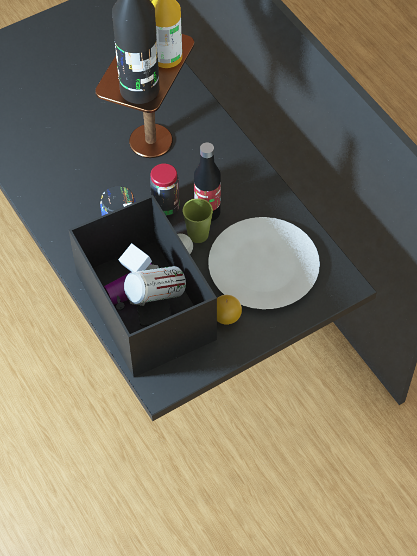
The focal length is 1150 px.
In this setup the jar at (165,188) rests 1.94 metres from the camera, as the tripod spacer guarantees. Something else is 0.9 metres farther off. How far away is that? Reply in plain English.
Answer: Going by the figure you gave, it's 2.84 metres.
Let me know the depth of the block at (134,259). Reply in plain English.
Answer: The block at (134,259) is at a depth of 1.82 metres.
